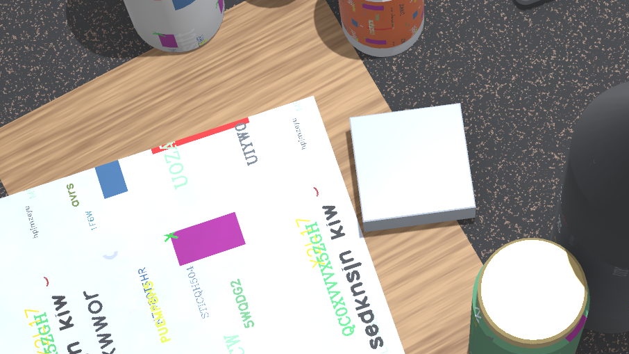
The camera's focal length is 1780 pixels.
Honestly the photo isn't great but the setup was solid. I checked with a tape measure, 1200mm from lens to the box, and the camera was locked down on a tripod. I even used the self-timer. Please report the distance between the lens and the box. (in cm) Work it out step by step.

Depth = 120.0 cm (given)
So the depth is 120.0 cm.
